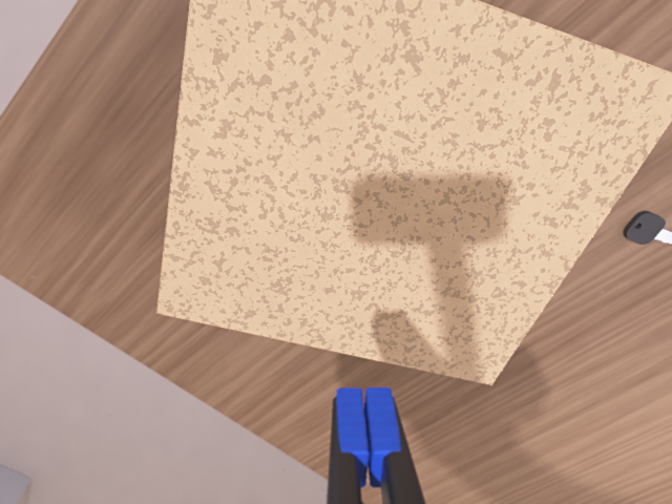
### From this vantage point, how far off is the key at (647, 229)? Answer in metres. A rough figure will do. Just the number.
0.25

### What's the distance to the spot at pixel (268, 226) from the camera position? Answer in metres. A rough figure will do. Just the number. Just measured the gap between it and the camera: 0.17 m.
0.17

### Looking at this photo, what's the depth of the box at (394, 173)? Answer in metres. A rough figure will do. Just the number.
0.16

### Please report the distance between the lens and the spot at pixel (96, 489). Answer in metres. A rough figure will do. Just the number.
1.95

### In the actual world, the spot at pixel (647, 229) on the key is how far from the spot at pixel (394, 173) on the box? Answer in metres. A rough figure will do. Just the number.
0.19

